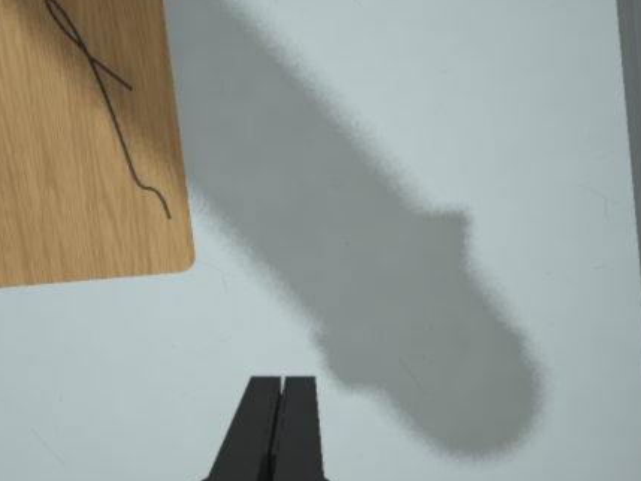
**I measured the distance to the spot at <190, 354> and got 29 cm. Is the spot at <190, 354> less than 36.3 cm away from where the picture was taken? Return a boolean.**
True

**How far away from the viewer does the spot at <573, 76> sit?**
27 cm.

